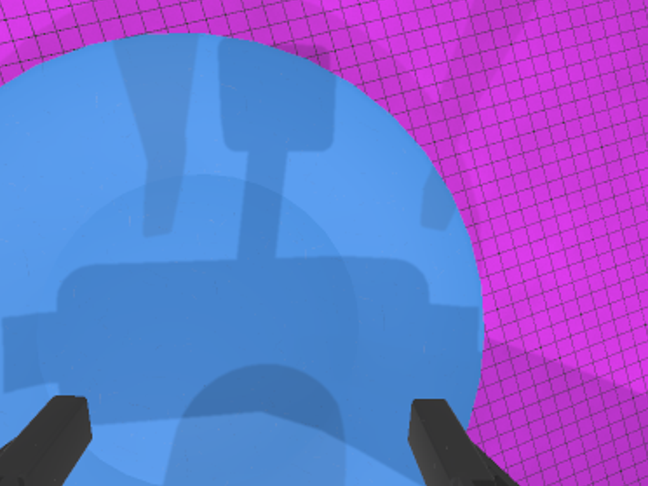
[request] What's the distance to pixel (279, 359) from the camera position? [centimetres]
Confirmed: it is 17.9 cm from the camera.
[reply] 17.9
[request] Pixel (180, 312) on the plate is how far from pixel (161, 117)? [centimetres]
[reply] 8.1
